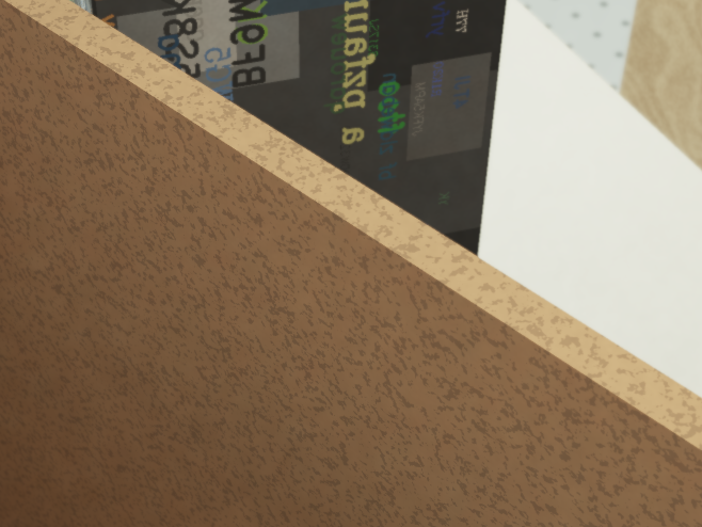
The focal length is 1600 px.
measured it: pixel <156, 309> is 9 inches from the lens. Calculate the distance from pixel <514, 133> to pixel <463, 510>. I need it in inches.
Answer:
12.9
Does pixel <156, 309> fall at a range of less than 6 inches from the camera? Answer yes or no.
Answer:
No
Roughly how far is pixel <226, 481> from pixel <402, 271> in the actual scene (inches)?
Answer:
3.1
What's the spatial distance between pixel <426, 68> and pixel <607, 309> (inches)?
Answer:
7.8
